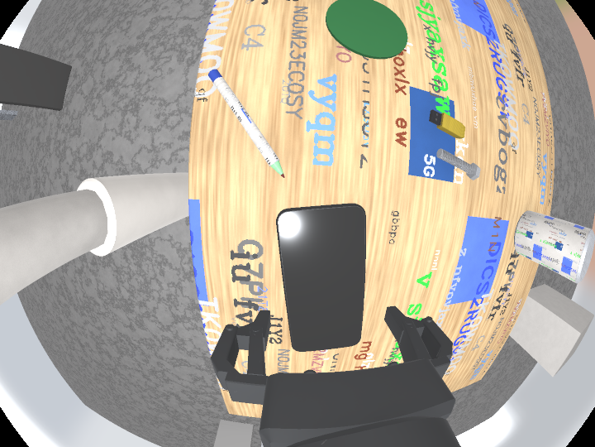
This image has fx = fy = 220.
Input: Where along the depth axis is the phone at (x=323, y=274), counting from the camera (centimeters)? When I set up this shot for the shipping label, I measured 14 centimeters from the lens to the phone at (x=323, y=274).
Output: 14
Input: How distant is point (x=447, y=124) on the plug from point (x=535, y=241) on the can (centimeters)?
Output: 14
